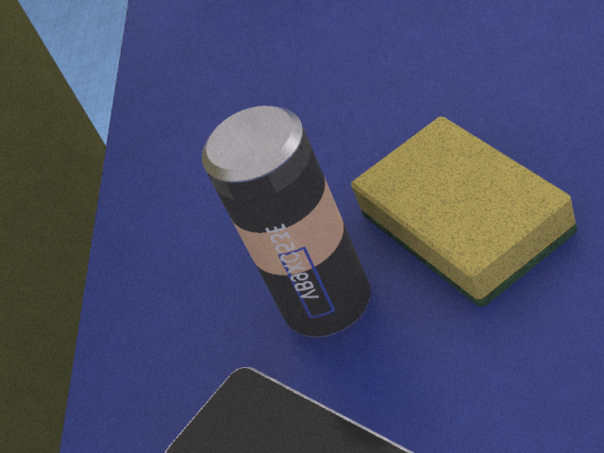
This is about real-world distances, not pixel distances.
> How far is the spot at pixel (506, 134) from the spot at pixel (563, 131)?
3.6 centimetres
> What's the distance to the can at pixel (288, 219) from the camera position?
53.5 centimetres
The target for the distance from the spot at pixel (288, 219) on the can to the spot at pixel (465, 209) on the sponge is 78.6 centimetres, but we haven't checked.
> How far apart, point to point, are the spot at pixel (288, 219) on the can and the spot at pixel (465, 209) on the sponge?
11.5 centimetres
